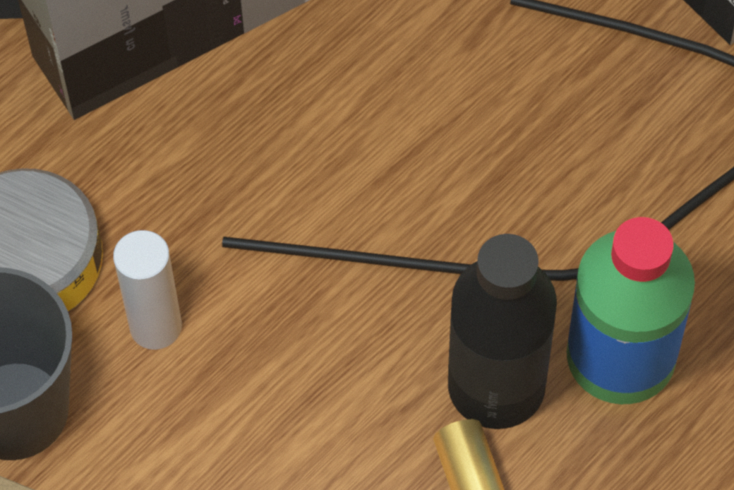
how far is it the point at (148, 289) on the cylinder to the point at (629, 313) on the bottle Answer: approx. 25.1 centimetres
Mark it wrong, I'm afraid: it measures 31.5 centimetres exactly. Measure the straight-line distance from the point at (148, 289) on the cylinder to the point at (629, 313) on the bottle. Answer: 31.5 centimetres
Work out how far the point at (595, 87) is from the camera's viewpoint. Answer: approx. 168.2 centimetres
